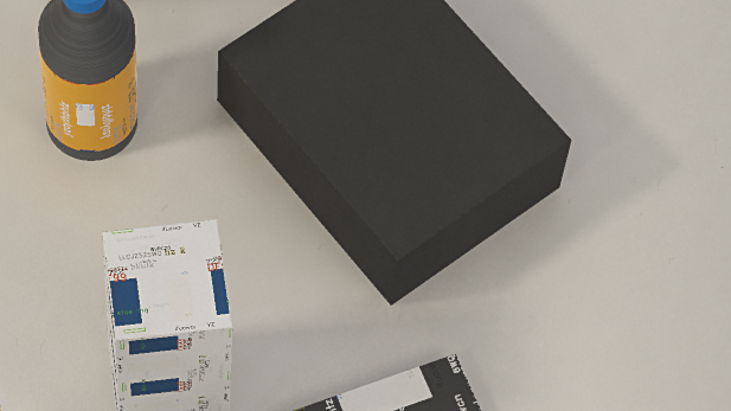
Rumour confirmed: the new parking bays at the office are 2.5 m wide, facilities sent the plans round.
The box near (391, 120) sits 2.01 m from the camera.
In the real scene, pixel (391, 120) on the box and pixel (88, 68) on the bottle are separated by 0.22 m, point to point.
